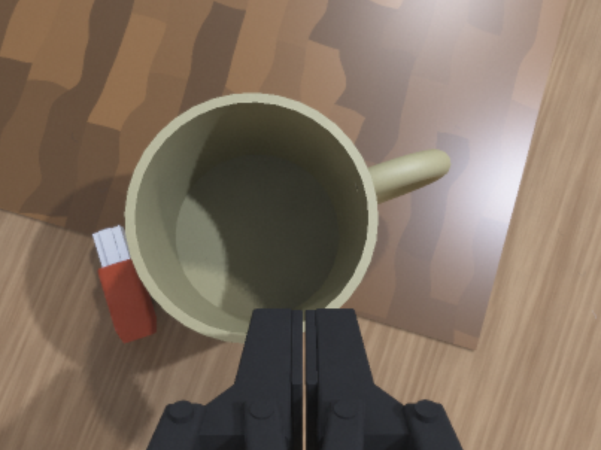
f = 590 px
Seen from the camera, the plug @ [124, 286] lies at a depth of 24.3cm.
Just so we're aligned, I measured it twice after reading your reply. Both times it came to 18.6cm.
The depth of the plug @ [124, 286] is 18.6cm.
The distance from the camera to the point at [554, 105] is 21.2cm.
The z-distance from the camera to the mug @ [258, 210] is 19.8cm.
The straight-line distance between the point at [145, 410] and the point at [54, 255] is 5.9cm.
